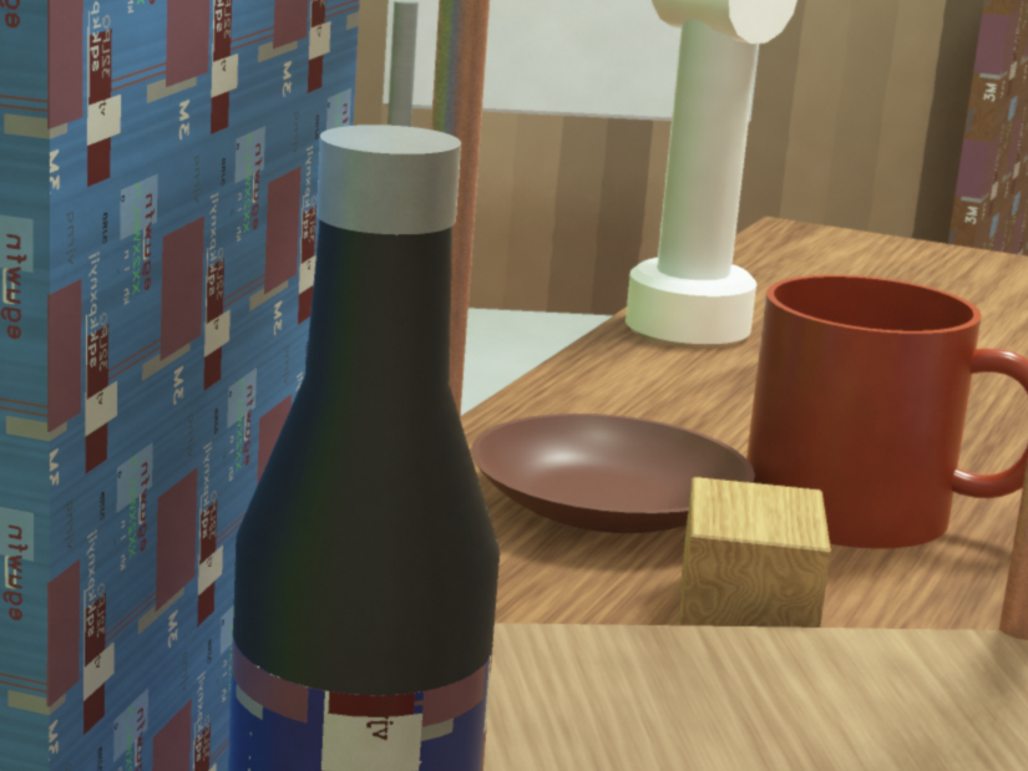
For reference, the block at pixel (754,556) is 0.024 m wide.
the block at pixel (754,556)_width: 0.024 m.
